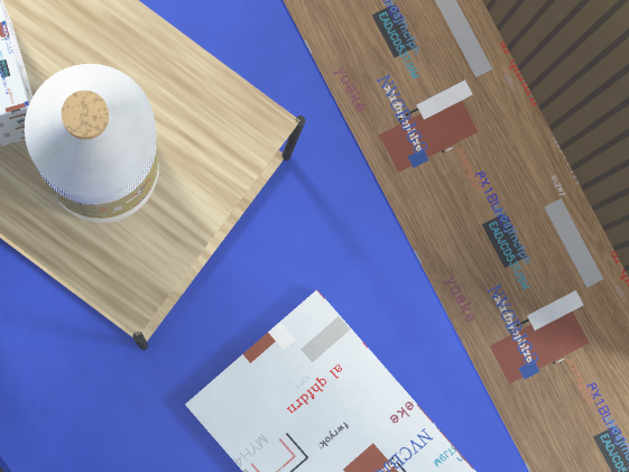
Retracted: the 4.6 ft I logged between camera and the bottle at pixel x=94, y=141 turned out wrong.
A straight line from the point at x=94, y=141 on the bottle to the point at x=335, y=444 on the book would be 1.9 ft long.
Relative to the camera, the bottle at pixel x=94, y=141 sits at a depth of 4.8 ft.
